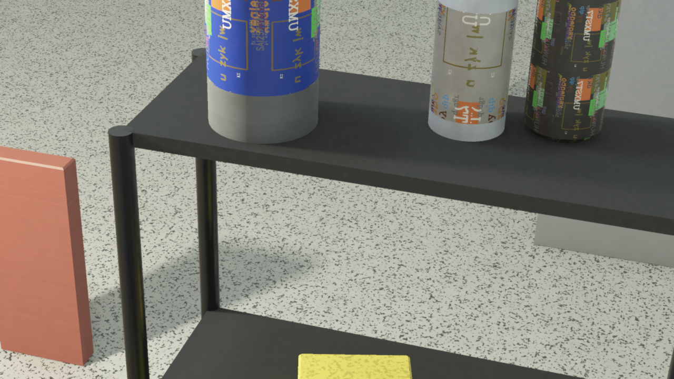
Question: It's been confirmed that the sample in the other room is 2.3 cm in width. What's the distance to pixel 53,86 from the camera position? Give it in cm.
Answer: 416.1 cm

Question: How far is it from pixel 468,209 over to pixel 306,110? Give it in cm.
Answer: 261.3 cm

